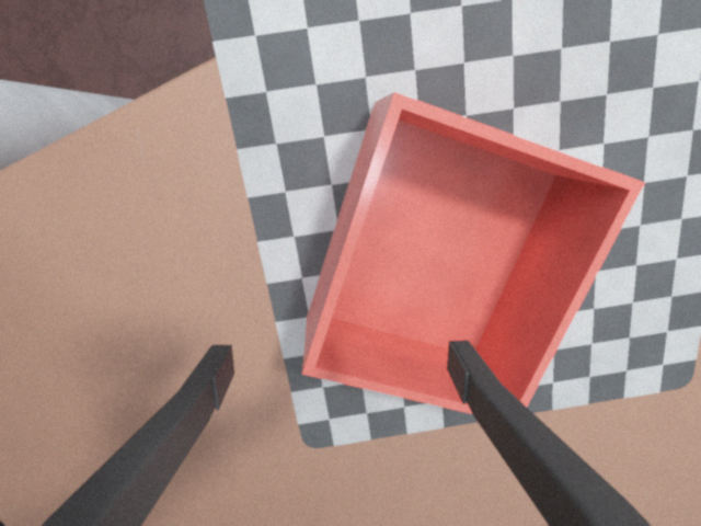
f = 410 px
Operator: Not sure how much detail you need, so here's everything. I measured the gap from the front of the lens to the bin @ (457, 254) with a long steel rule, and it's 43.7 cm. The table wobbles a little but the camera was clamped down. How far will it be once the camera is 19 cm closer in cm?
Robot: That comes to 24.7 cm.
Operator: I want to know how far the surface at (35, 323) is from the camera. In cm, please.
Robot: Depth: 43.4 cm.
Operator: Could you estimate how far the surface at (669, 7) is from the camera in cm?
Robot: The depth is 37.8 cm.
